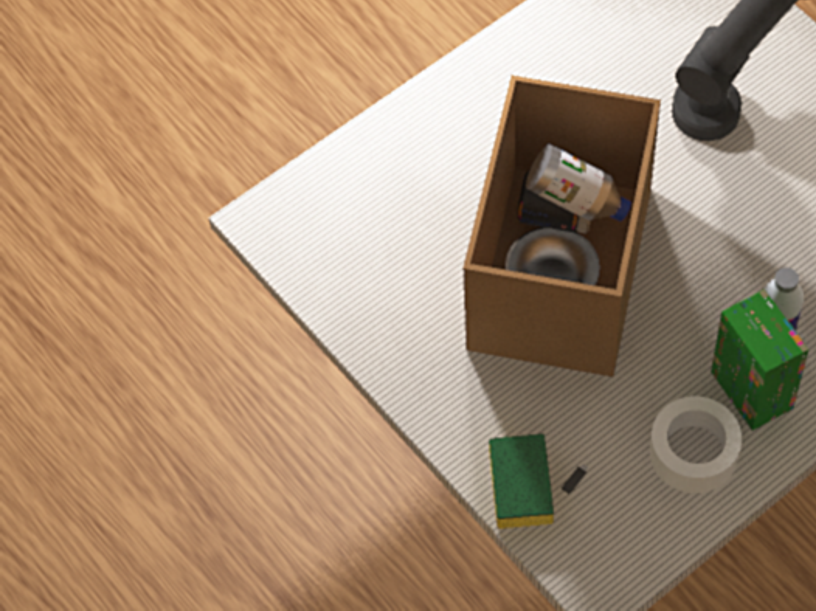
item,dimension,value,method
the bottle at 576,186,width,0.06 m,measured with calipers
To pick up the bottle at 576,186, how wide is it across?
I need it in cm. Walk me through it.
True span ≈ 6.0 cm (from the question)
There's nothing to calculate: the width is 6.0 cm.
